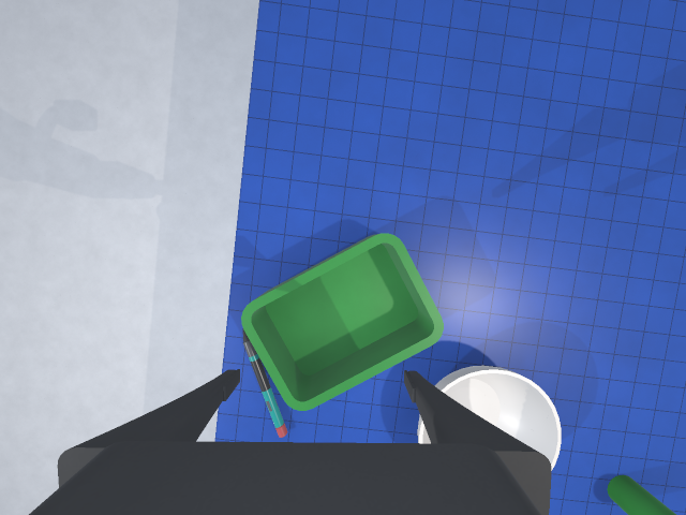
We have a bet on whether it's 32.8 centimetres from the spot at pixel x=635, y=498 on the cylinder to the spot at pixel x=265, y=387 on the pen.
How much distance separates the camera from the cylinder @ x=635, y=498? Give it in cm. 25.8
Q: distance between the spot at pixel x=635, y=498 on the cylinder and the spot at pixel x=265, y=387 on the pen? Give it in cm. 35.3
